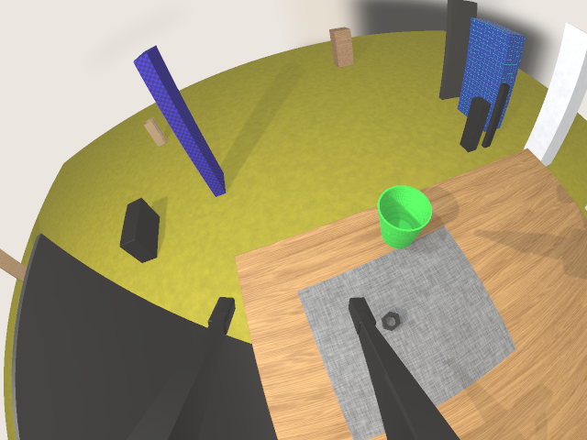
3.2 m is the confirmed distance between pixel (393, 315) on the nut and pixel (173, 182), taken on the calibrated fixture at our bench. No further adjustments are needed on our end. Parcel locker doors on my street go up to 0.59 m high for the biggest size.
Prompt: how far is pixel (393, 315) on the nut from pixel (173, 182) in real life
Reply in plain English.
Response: A string stretched from pixel (393, 315) on the nut to pixel (173, 182) would measure 3.2 m.

